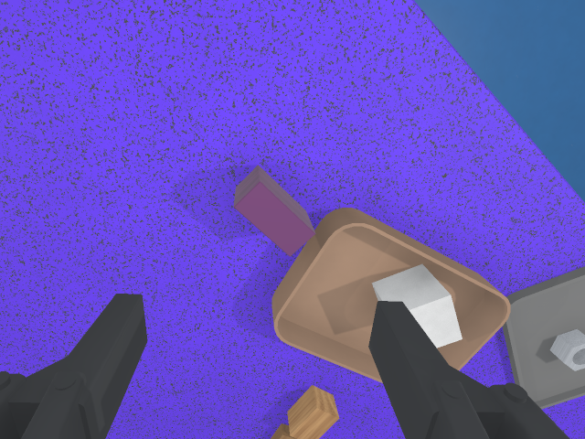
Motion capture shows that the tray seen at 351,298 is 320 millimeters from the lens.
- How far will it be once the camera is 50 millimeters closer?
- 270 millimeters
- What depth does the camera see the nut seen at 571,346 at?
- 350 millimeters
